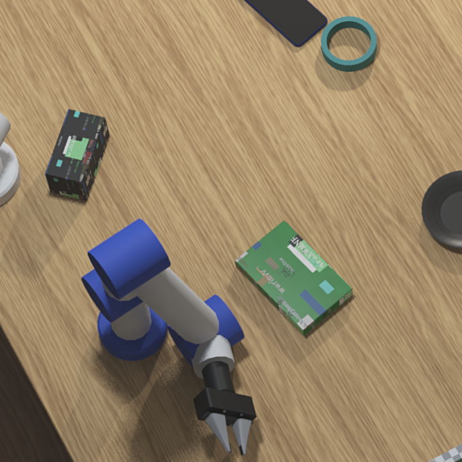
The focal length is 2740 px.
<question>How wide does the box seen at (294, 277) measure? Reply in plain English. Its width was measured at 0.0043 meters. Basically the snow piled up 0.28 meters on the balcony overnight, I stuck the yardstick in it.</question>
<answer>It looks closer to 0.11 meters, so I'd double-check that 0.0043 meters.</answer>
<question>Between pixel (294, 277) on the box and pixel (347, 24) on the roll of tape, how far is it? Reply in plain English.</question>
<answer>Straight line: 0.49 meters.</answer>
